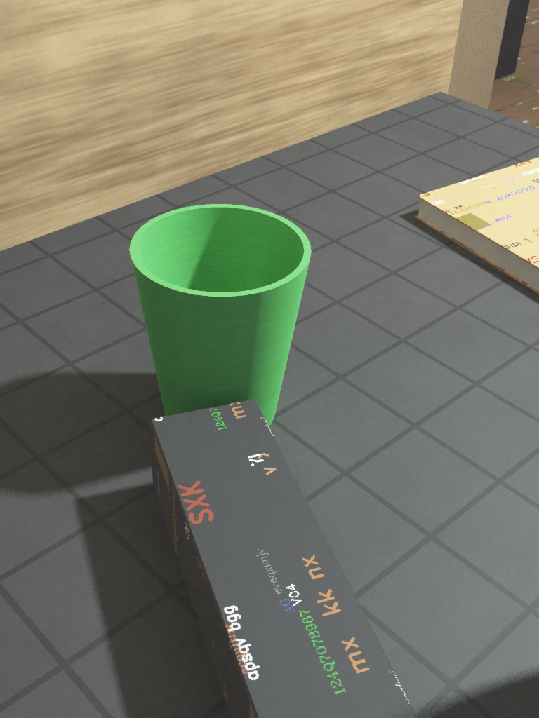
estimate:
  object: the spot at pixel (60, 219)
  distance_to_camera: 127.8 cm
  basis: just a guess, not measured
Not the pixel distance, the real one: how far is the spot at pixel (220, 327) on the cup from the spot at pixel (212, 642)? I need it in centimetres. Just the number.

12

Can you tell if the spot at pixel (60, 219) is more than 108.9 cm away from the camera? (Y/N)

N

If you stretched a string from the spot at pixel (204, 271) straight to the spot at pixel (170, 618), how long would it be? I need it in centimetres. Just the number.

16.1

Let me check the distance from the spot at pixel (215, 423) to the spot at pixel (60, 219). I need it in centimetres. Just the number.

24.9

